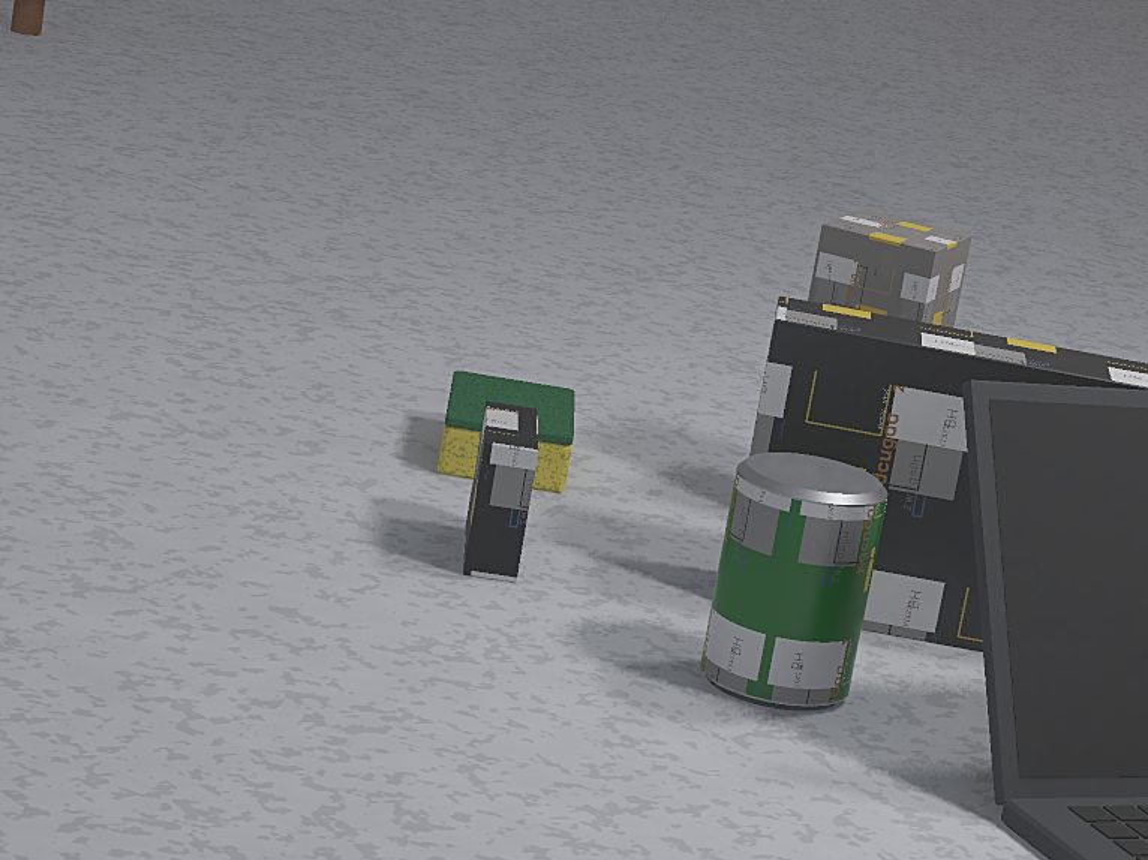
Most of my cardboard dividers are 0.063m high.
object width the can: 0.07m
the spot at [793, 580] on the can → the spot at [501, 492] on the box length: 0.2m
